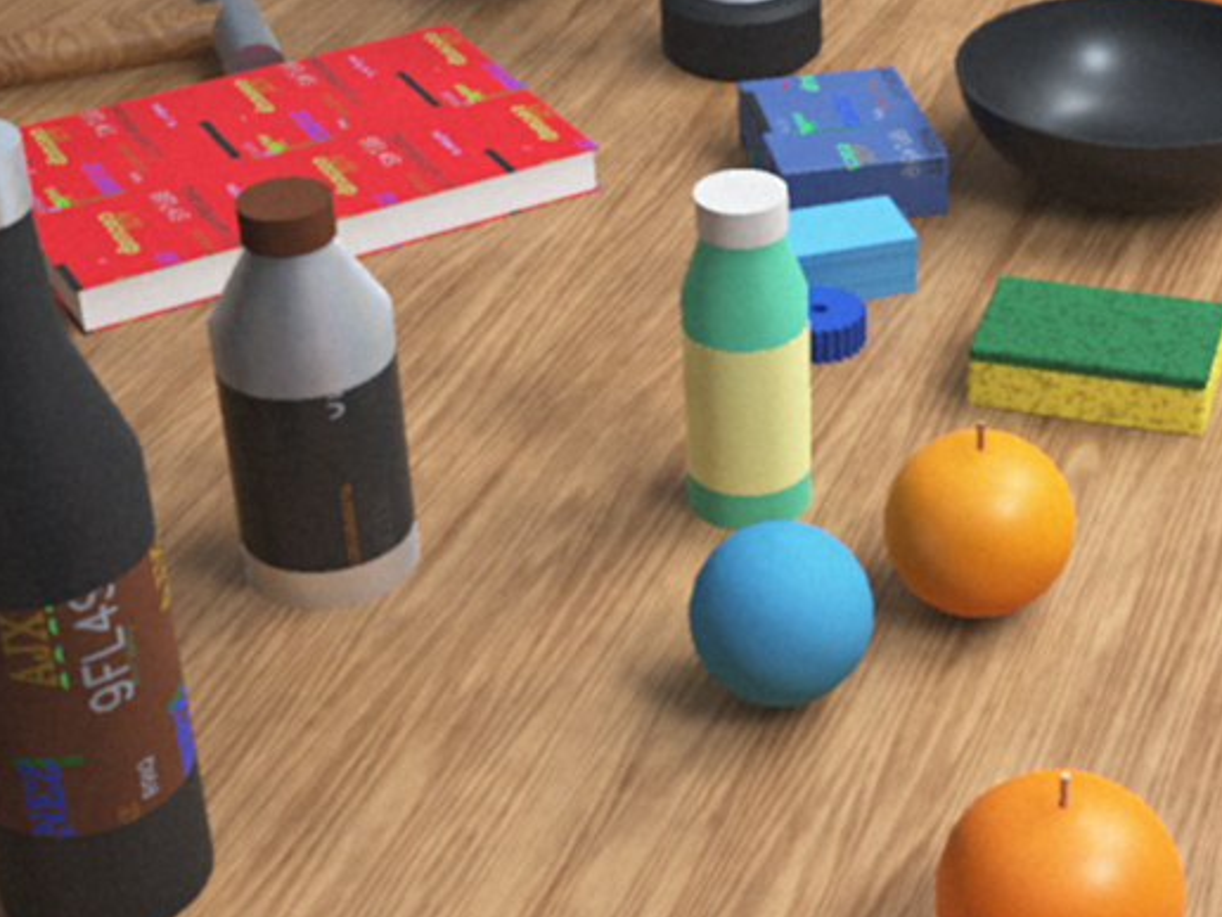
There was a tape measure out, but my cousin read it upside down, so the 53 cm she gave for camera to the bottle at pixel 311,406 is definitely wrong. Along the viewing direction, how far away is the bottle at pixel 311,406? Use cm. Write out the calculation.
Real size ≈ 5.6 cm
Edge pixels: (220, 405), (399, 379)
Size in pixels = √((399 − 220)² + (405 − 379)²) = 181 px
Focal length ≈ 2550 px
Depth = focal length × real size ÷ size in pixels = 2550 × 5.6 ÷ 181 = 78.9 cm
